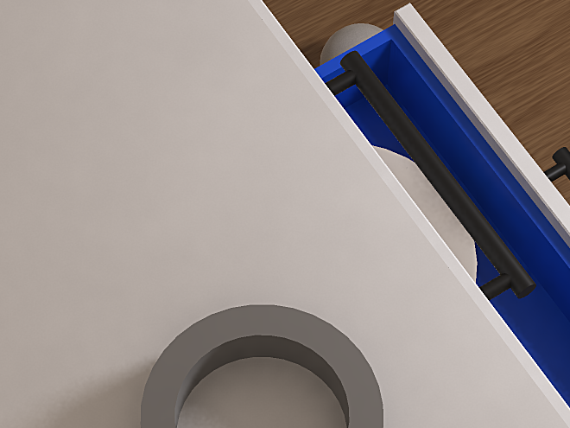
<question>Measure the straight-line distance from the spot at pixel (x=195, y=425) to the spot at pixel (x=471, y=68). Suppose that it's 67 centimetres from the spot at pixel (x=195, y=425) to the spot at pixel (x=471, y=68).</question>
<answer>67 centimetres</answer>
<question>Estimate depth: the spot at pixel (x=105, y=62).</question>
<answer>114 centimetres</answer>
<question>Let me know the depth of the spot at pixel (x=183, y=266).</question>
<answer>109.1 centimetres</answer>
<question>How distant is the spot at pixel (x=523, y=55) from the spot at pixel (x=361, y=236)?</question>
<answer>60.7 centimetres</answer>
